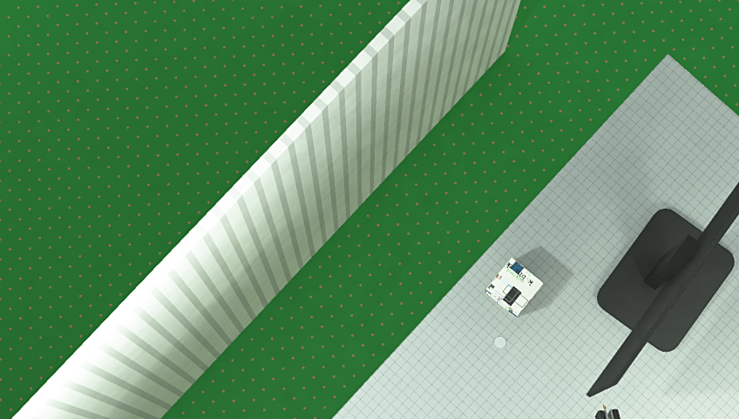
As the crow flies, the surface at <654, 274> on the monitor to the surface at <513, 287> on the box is 0.24m.
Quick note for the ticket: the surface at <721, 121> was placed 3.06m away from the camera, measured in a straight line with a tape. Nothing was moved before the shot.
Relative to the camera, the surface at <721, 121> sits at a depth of 3.06m.
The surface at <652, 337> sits 2.99m from the camera.
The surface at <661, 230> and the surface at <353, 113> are 0.57m apart.
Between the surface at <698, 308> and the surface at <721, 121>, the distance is 0.33m.
